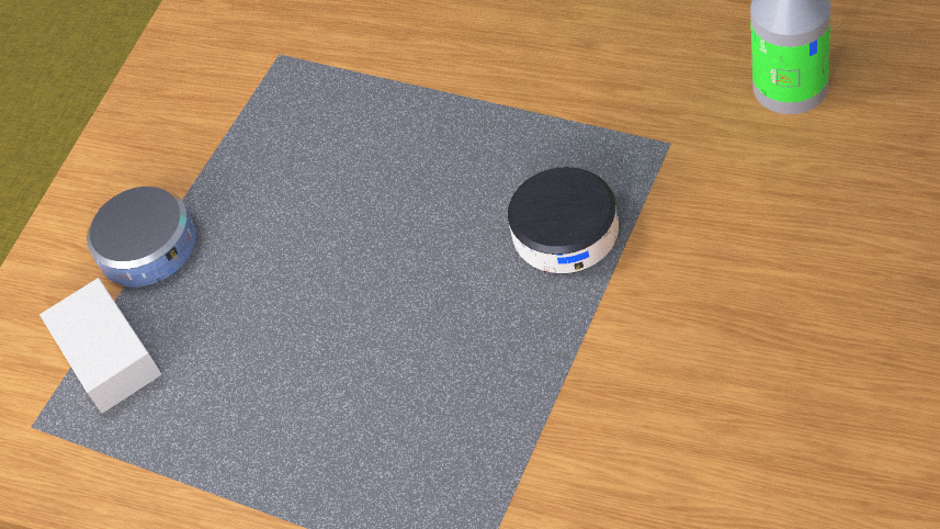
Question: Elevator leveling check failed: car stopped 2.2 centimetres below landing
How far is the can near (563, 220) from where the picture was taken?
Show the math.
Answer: Physical size ≈ 8.3 cm
Opposite edges: (510, 231), (615, 210)
Size in pixels = √((615 − 510)² + (231 − 210)²) = 107 px
Focal length ≈ 1480 px
Depth = focal length × physical size ÷ size in pixels = 1480 × 8.3 ÷ 107 = 114.8 cm
